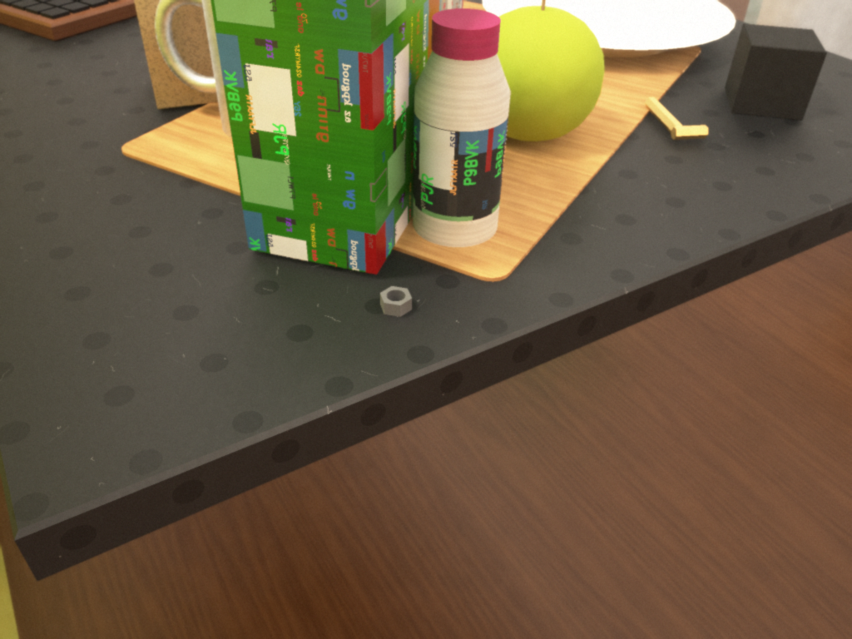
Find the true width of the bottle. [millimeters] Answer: 43 mm
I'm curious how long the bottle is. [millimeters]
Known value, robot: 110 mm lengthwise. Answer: 110 mm
